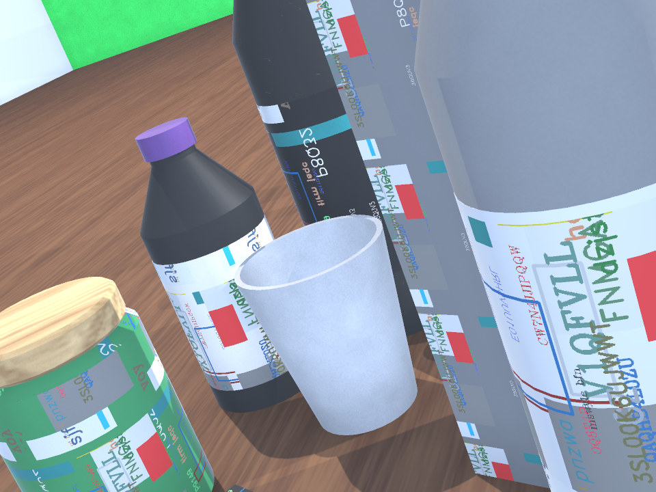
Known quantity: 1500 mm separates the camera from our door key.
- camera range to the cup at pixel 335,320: 405 mm
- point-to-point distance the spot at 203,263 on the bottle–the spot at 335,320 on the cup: 93 mm
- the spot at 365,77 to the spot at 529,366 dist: 120 mm
